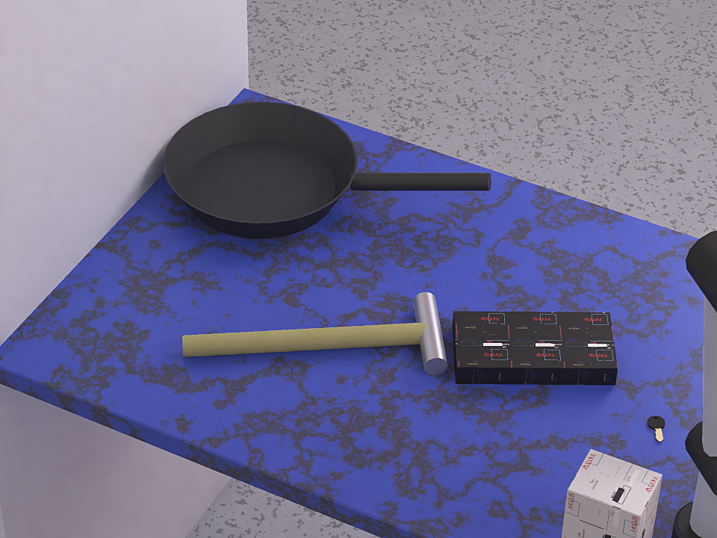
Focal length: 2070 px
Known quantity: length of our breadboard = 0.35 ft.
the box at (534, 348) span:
0.6 ft
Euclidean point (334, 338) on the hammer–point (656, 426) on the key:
1.2 ft
